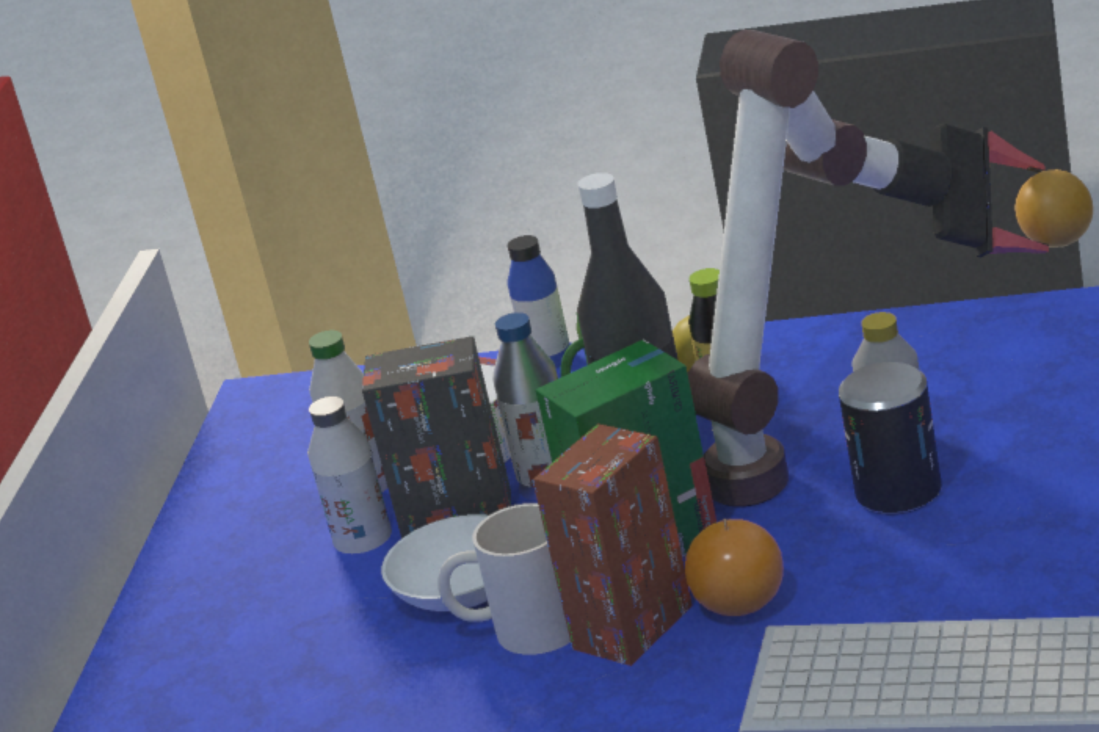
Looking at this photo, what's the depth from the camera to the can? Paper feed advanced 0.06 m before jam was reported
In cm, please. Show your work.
True size ≈ 12.6 cm
Opposite edges: (878, 364), (903, 513)
Size in pixels = √((903 − 878)² + (513 − 364)²) = 151 px
Focal length ≈ 2530 px
Distance from the camera = focal length × true size / size in pixels = 2530 × 12.6 / 151 = 211.1 cm
